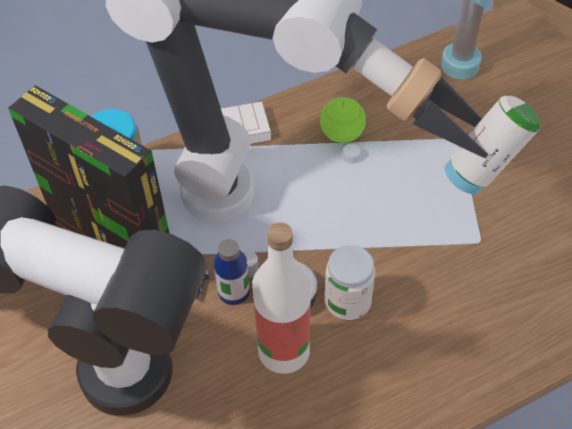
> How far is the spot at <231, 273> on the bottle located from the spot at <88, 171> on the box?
251 mm.
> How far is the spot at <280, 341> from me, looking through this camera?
1155 mm.
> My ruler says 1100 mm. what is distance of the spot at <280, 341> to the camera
1100 mm.
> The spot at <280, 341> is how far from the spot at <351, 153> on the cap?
402 mm.
